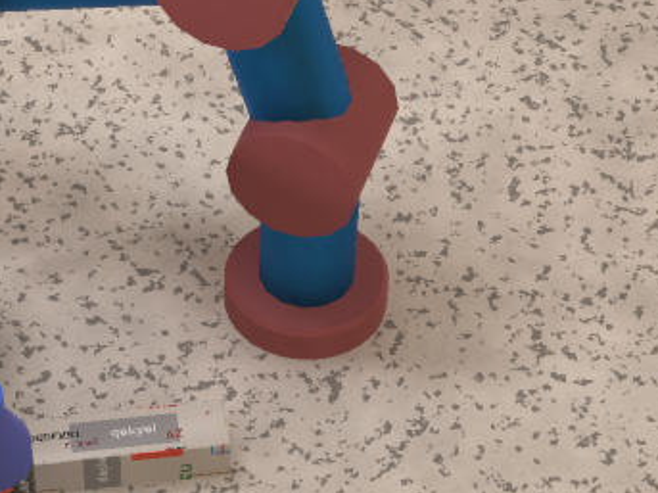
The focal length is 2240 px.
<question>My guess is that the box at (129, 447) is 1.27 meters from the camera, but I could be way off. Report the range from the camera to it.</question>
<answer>1.66 meters.</answer>
